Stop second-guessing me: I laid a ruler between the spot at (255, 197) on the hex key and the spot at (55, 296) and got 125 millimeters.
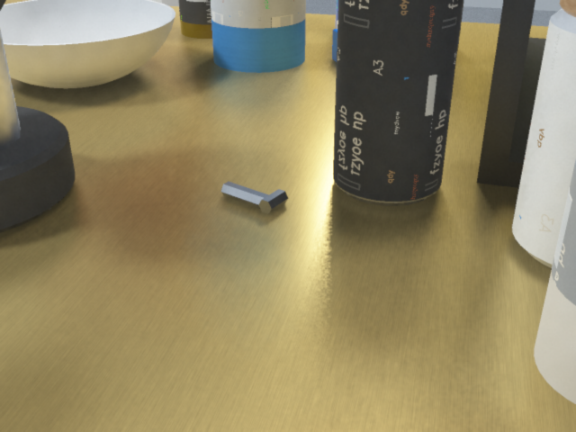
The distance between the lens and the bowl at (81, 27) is 671 millimeters.
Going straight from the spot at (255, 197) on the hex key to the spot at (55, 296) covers 125 millimeters.
